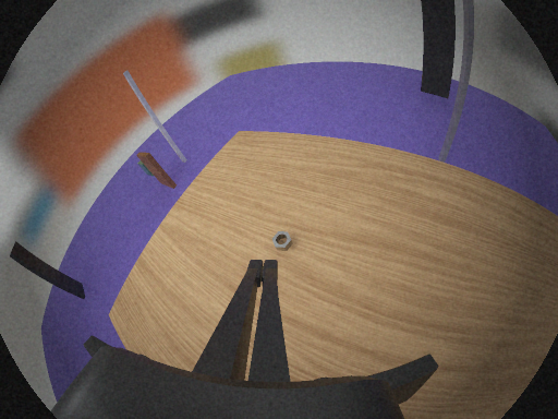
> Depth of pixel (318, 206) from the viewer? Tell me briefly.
31 cm.
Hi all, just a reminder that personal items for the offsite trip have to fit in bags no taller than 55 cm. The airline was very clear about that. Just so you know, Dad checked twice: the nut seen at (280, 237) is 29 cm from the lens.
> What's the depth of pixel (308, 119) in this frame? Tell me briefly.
187 cm.
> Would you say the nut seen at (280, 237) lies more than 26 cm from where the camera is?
yes
